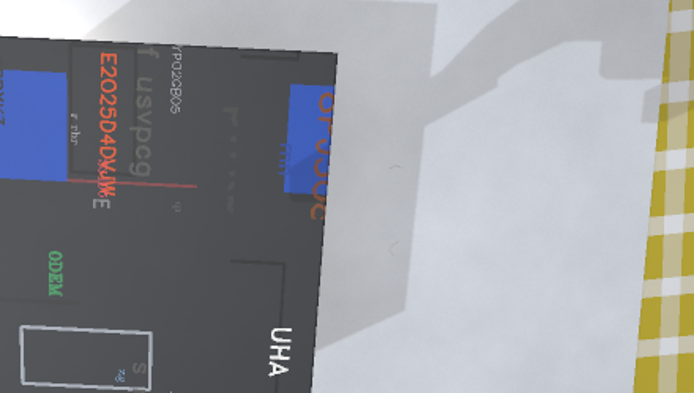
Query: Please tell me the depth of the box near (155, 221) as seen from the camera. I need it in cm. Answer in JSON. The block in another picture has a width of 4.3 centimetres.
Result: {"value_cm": 17.7}
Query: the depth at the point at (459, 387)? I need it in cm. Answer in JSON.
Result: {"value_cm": 26.4}
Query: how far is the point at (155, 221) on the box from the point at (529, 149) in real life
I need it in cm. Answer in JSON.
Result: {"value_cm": 16.9}
